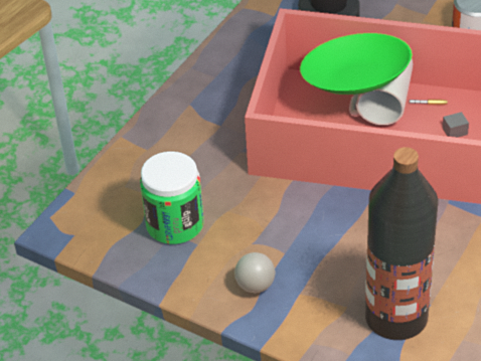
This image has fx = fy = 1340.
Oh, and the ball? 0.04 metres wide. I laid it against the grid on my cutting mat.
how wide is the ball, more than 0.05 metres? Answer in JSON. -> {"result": false}
